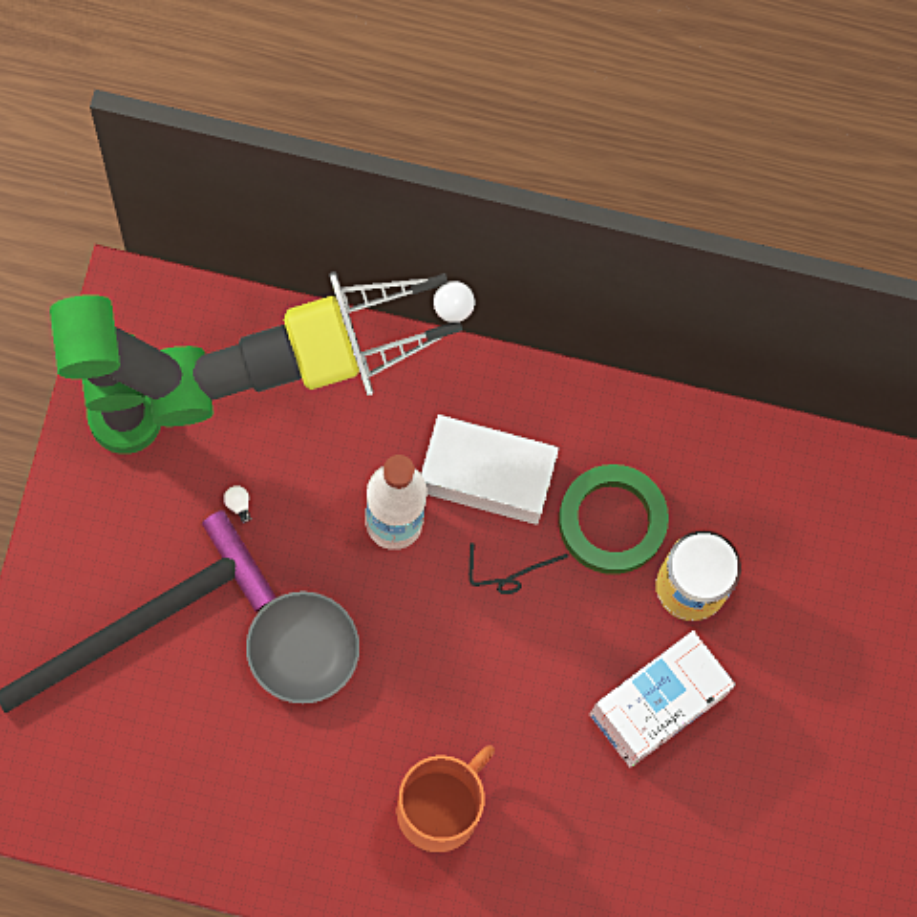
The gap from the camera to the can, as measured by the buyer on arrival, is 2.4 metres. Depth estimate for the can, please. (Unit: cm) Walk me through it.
Depth = 240.0 cm (from the question)
No estimate is needed, so the answer is 240.0 cm.
